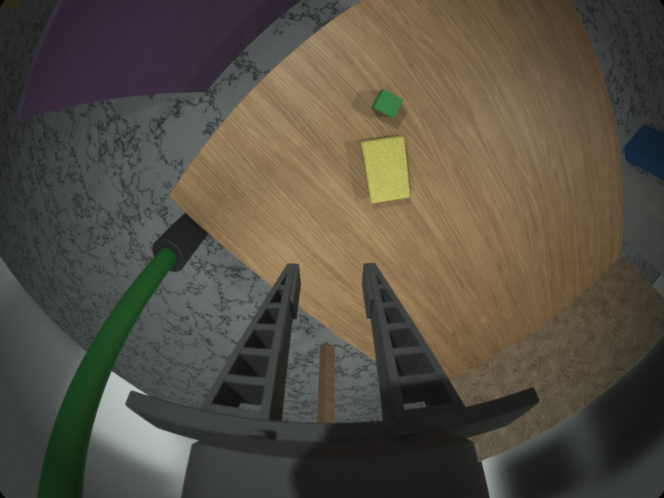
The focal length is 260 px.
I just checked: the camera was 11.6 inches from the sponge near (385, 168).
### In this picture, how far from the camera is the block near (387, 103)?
9.8 inches.

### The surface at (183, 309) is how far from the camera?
48.8 inches.

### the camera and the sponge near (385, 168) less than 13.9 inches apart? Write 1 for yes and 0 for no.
1

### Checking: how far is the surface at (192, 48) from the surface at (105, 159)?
30.8 inches.

